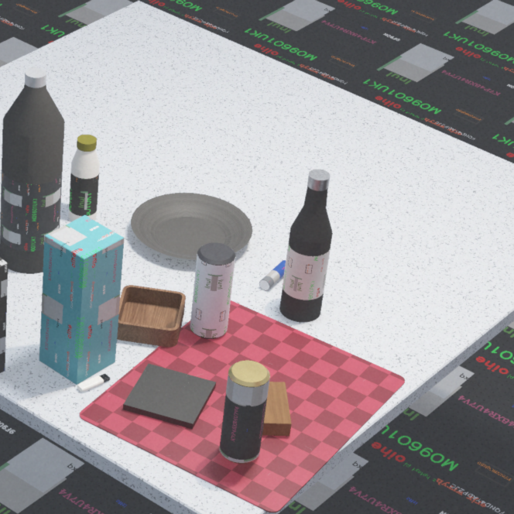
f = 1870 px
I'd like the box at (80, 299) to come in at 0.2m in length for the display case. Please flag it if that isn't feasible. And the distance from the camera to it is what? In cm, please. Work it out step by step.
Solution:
Actual size ≈ 22.8 cm
Endpoints: (73, 382), (85, 216)
Apparent size = √((85 − 73)² + (382 − 216)²) = 166 px
Depth = focal length × actual size / apparent size = 1870 × 22.8 / 166 = 256.8 cm
